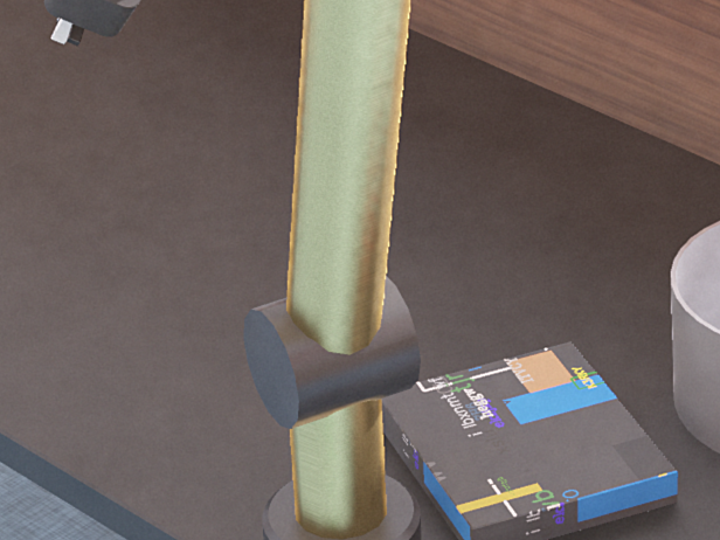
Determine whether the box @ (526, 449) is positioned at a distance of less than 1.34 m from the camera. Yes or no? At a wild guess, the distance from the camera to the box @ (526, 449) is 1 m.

No

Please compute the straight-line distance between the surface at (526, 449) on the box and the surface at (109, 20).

It's about 0.39 m.

